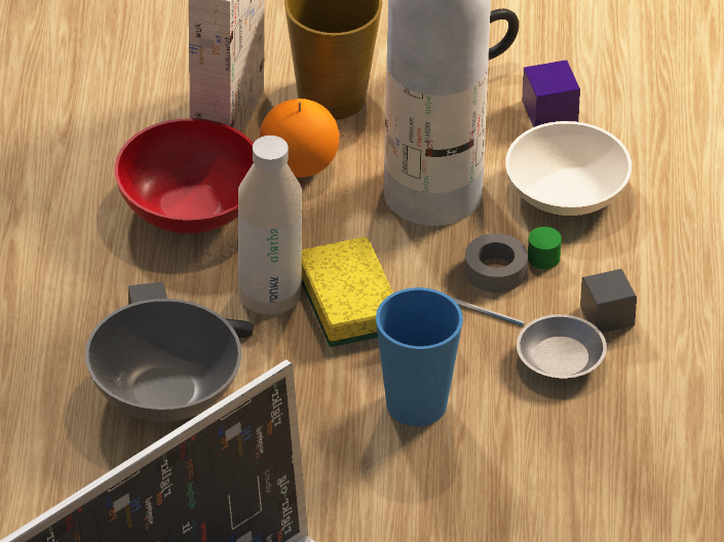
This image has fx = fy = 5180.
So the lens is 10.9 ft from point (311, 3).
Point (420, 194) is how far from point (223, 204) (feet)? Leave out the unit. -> 0.4
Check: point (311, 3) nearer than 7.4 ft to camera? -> no
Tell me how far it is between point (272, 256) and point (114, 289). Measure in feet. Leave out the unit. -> 0.4
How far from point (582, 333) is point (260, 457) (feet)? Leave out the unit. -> 0.9
